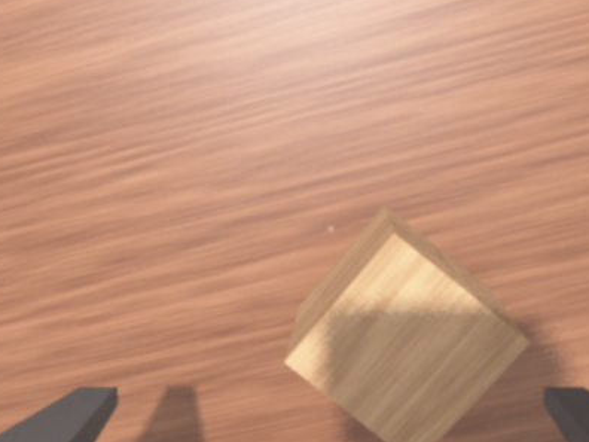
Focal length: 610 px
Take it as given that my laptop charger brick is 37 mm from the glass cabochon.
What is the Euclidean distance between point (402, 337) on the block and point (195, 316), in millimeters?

around 70 mm

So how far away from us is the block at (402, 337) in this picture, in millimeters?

around 138 mm

